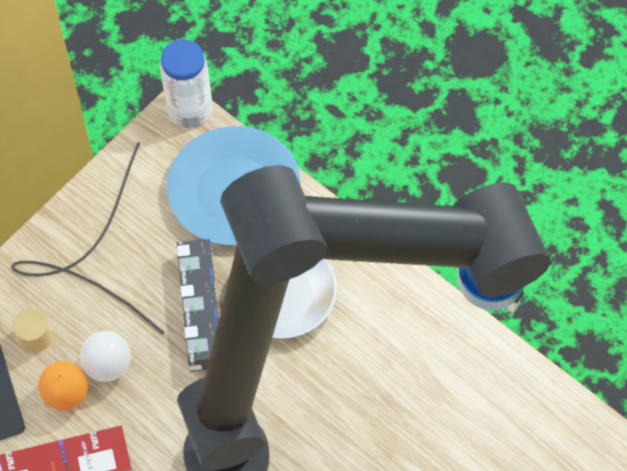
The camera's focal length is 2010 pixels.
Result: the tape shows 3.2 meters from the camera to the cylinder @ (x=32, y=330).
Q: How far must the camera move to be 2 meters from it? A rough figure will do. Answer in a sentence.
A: Going by the figure you gave, it's 1.2 meters.
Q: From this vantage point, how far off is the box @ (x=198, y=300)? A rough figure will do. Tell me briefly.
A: Depth: 3.2 meters.
